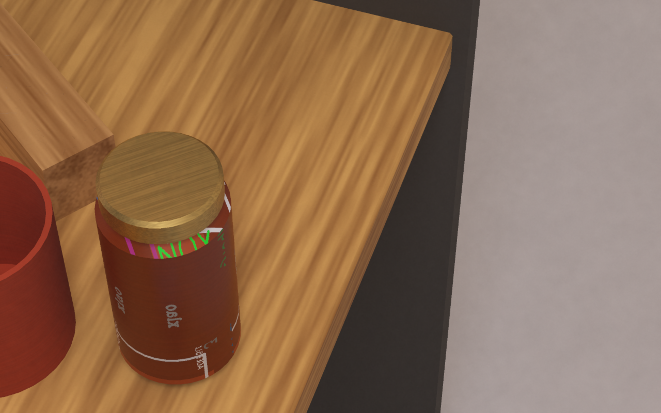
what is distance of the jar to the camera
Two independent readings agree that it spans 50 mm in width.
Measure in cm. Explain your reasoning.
True size ≈ 5.0 cm (given)
Edge pixels: (104, 268), (234, 247)
Apparent size = sqrt((234 - 104)^2 + (268 - 247)^2) = 132 px
Focal length ≈ 1600 px
Distance = focal length * true size / apparent size = 1600 * 5.0 / 132 = 60.6 cm
